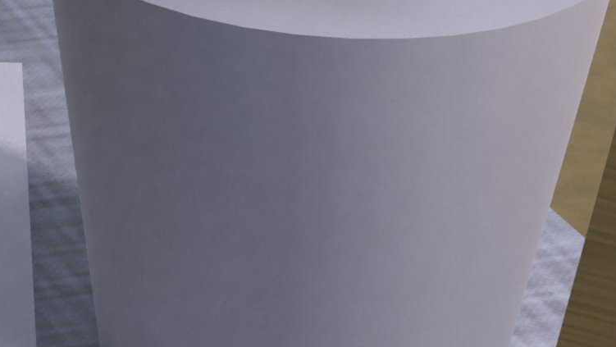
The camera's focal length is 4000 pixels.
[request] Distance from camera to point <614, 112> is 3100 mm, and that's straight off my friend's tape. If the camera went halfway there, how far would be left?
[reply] 1550 mm
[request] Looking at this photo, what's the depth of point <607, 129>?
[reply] approximately 3070 mm
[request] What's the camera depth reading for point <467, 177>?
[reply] approximately 766 mm
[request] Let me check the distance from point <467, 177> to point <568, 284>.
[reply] approximately 128 mm
